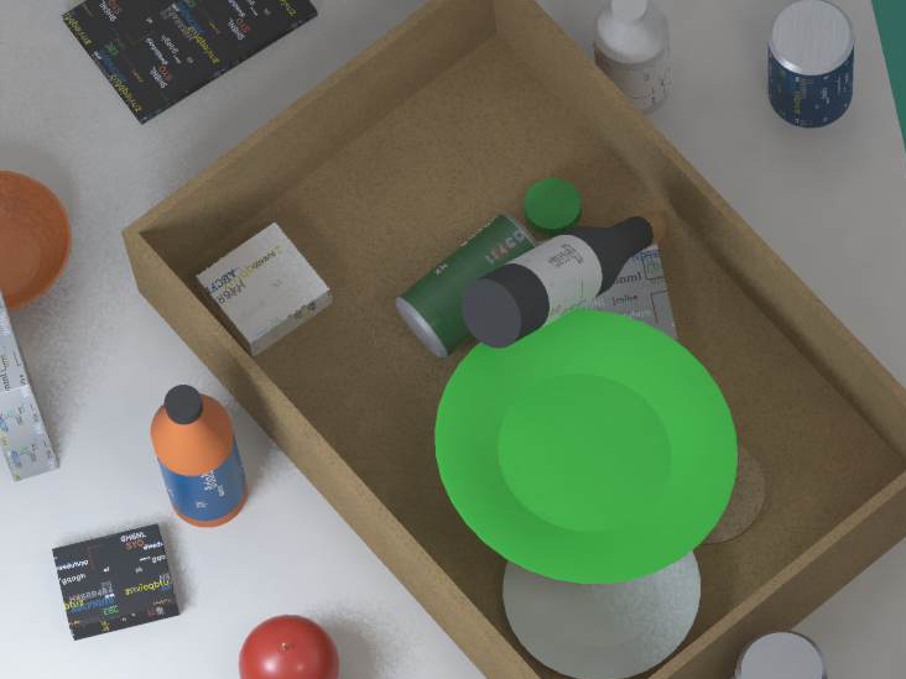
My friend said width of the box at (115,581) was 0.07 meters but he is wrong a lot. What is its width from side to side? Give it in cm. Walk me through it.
Distance: about 402.3 cm
Edge pixels: (62, 594), (168, 569)
Size in pixels = sqrt((168 - 62)^2 + (594 - 569)^2) = 109 px
Focal length: about 4850 px
True size = distance * size in pixels / focal length = 402.3 * 109 / 4850 = 9.0 cm
